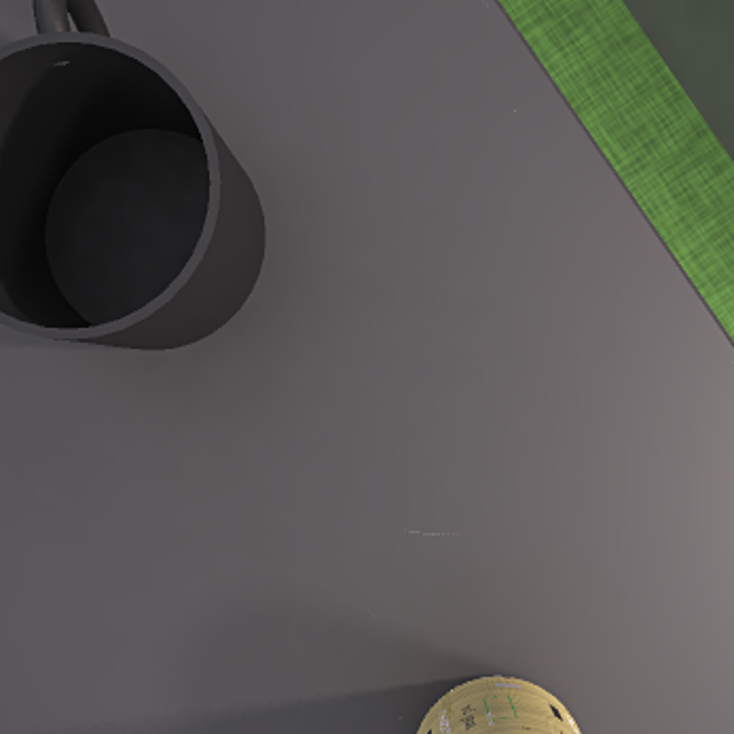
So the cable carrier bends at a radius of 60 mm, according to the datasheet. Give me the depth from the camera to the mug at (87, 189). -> 415 mm
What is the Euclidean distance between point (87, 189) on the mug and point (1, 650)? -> 184 mm
